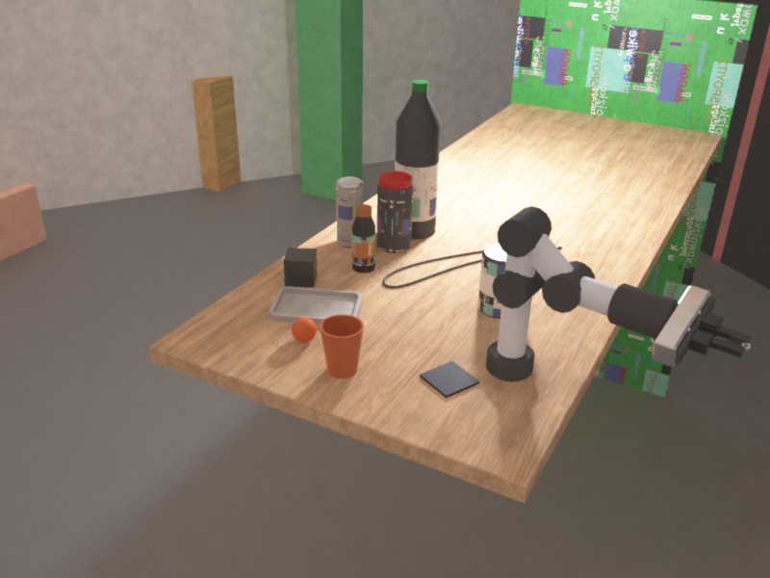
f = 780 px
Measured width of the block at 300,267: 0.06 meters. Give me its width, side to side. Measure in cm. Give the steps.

True span = 6.0 cm, as given
No estimate is needed, so the answer is 6.0 cm.
